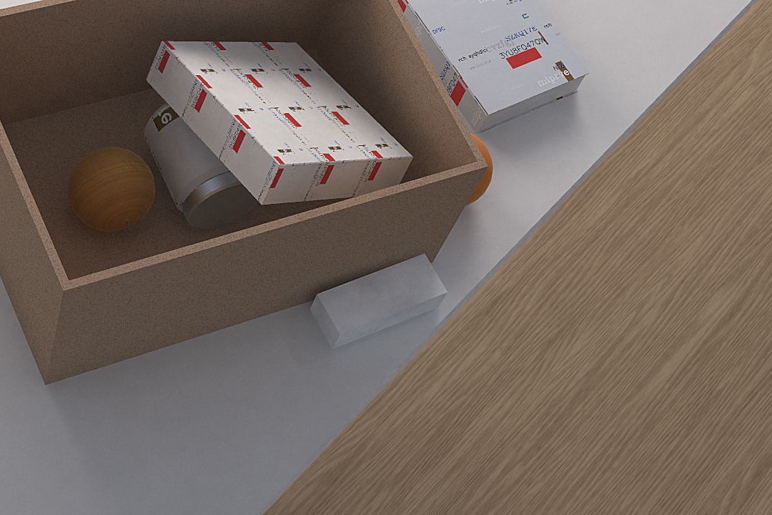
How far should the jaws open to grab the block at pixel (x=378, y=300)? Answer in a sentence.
The physical width of the block at pixel (x=378, y=300) comes out to 0.05 m.
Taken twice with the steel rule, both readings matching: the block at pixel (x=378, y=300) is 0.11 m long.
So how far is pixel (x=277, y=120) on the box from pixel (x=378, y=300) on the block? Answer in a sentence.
The direct distance between pixel (x=277, y=120) on the box and pixel (x=378, y=300) on the block works out to 0.18 m.
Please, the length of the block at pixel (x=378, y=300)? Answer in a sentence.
Along its longest axis, the block at pixel (x=378, y=300) measures 0.11 m.
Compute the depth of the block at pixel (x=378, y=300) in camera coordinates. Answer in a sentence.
The camera sees the block at pixel (x=378, y=300) at a depth of 1.36 m.
